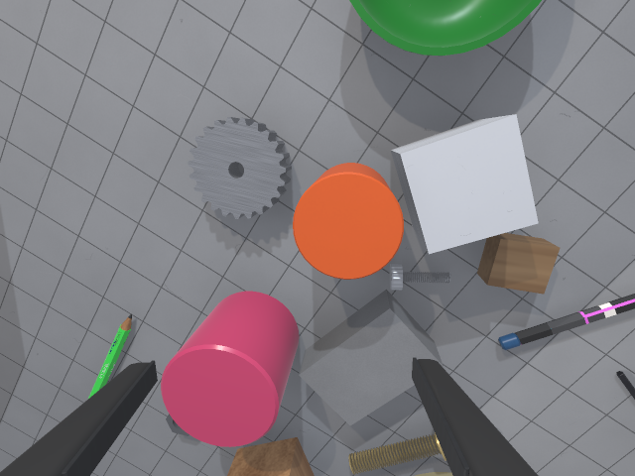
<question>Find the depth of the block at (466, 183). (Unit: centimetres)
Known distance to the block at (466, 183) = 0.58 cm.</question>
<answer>About 13.7 cm, going by the photo. Is 0.58 cm a typo?</answer>
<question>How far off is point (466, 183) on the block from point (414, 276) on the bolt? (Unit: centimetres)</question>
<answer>around 6.5 cm</answer>
